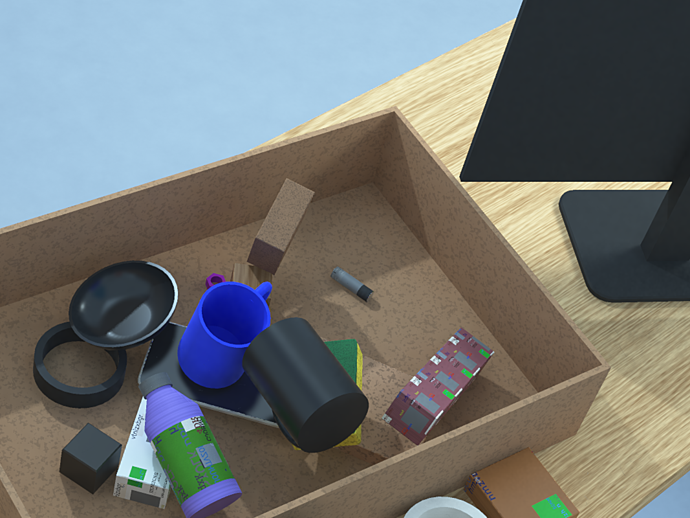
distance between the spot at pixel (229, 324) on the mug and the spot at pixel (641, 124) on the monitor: 0.5 meters.
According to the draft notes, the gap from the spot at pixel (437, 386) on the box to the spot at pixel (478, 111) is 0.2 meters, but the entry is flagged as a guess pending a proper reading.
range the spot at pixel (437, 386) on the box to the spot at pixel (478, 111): 0.5 meters.
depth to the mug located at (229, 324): 1.7 meters.
